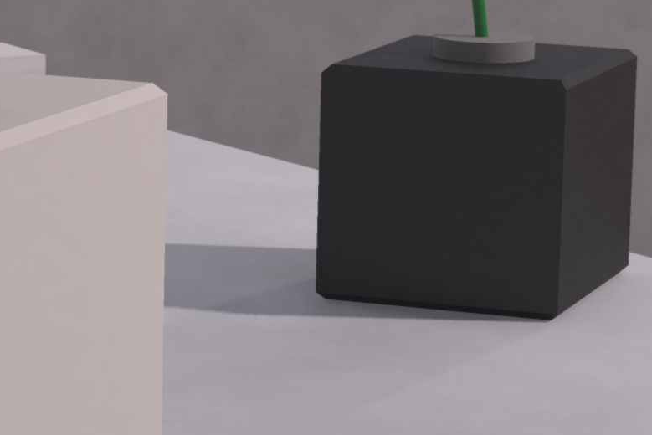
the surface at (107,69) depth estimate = 4475 millimeters
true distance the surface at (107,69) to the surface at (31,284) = 3963 millimeters
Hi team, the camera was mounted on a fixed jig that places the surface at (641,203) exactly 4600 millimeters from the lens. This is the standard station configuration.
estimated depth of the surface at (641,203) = 4600 millimeters
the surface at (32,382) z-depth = 529 millimeters
